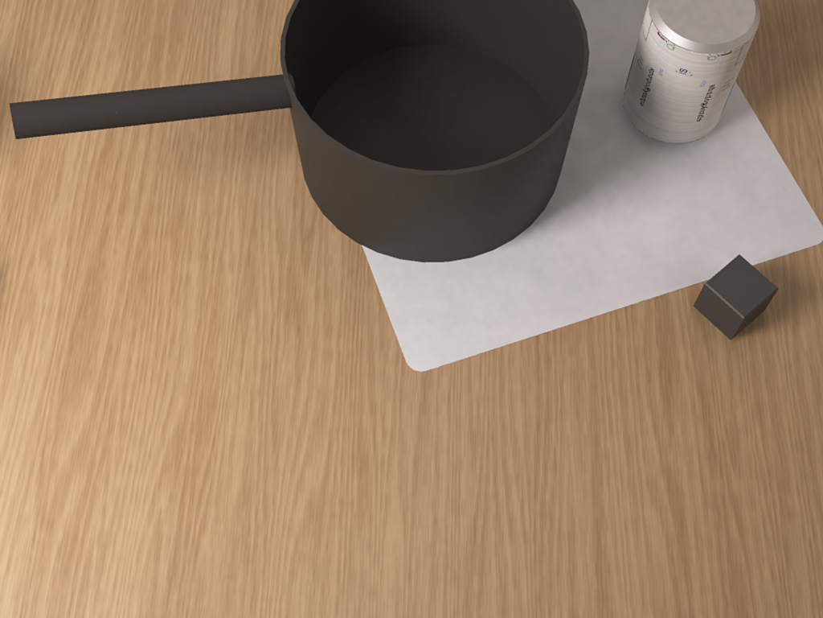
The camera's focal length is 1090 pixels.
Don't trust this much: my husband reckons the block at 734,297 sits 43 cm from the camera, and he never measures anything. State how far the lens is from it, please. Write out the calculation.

Actual size ≈ 4.6 cm
Endpoints: (711, 322), (758, 271)
Size in pixels = √((758 - 711)² + (322 - 271)²) = 69 px
Depth = focal length × actual size / size in pixels = 1090 × 4.6 / 69 = 72.7 cm
